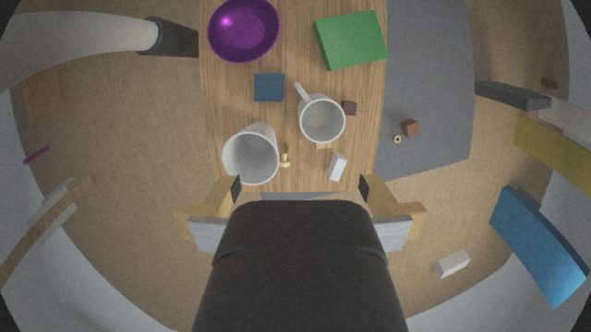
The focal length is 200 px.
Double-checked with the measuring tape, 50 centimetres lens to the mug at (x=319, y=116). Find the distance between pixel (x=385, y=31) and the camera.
40 centimetres
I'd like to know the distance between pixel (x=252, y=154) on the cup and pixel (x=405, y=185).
166.2 centimetres
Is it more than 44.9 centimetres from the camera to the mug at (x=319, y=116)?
yep
